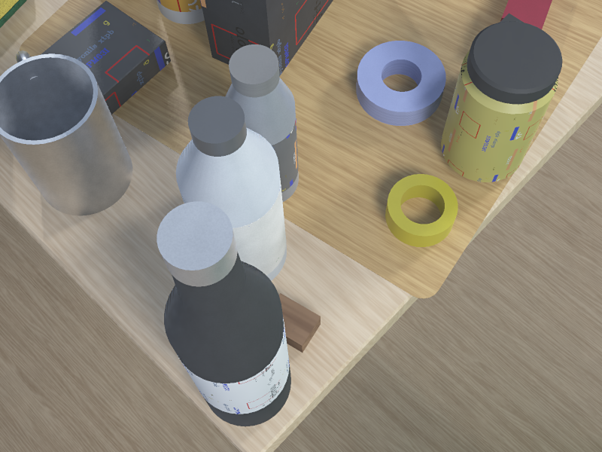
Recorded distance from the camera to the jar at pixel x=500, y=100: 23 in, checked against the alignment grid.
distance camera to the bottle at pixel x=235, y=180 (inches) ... 20
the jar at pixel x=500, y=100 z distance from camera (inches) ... 23
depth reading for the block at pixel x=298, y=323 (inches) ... 24
